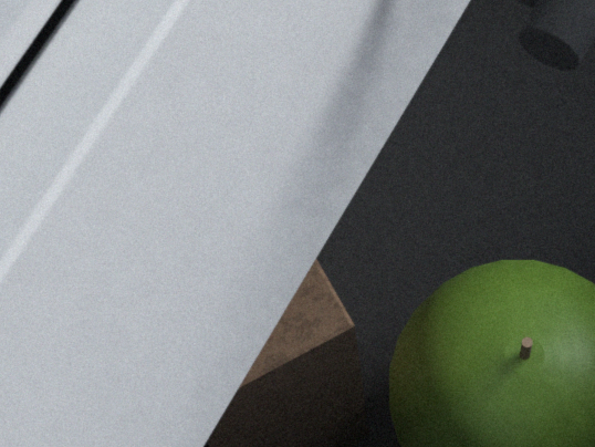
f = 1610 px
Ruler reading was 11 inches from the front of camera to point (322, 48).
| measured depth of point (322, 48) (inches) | 11 |
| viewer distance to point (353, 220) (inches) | 20 |
